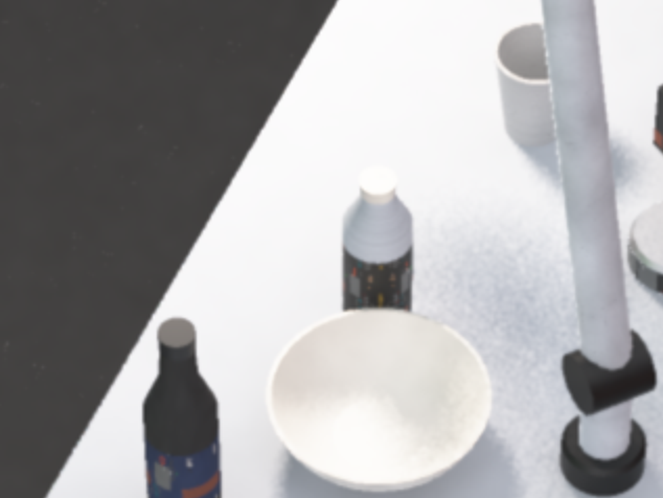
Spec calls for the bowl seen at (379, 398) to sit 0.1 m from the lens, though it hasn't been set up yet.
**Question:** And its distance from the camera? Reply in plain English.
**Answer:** Roughly 3.45 m.

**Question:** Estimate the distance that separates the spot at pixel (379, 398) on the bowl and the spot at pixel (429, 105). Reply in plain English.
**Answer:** approx 0.33 m

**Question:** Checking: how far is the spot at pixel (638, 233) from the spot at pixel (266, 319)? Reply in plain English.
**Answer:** Just about 0.32 m.

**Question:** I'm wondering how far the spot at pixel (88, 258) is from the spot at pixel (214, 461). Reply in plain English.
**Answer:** It's about 1.1 m.

